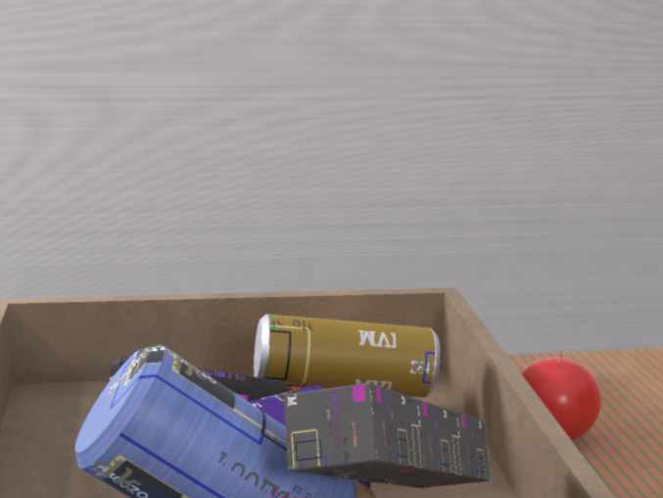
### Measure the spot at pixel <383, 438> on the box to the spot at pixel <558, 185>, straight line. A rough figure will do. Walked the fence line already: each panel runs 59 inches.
37 inches

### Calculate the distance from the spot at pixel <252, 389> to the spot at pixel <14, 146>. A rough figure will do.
25 inches

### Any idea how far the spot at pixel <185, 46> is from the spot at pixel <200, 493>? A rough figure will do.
33 inches

